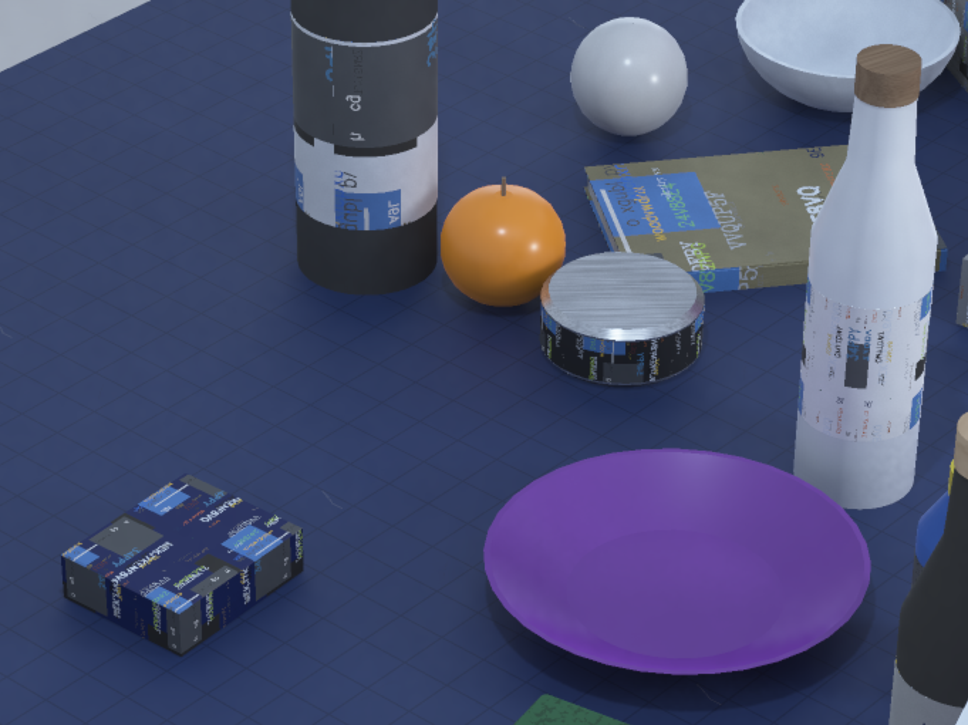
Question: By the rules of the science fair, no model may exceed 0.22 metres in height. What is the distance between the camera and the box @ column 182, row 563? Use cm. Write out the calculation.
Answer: Real size ≈ 9.2 cm
Edge pixels: (104, 617), (259, 509)
Size in the image = √((259 - 104)² + (617 - 509)²) = 189 px
Focal length ≈ 3580 px
Distance from the camera = focal length × real size / size in the image = 3580 × 9.2 / 189 = 174.3 cm
